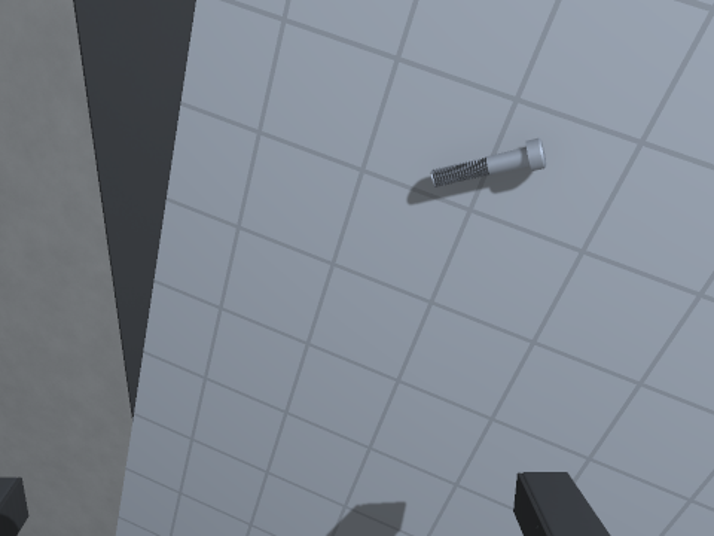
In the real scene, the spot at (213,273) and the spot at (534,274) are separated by 0.08 metres, point to point.
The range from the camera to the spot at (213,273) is 0.17 metres.
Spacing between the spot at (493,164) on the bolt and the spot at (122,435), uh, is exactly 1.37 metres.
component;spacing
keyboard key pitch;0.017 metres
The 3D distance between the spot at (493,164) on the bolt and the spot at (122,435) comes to 1.37 metres.
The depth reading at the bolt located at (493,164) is 0.13 metres.
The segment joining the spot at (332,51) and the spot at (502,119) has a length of 0.04 metres.
